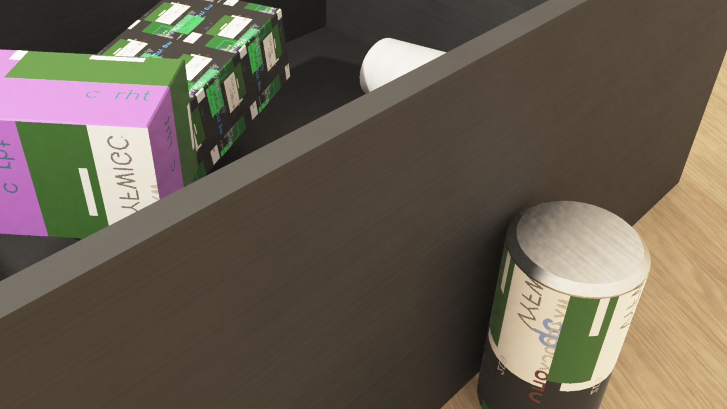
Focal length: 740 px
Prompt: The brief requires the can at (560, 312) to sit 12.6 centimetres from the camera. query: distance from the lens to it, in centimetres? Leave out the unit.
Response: 33

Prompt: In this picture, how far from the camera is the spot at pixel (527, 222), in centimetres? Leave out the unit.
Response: 35.3

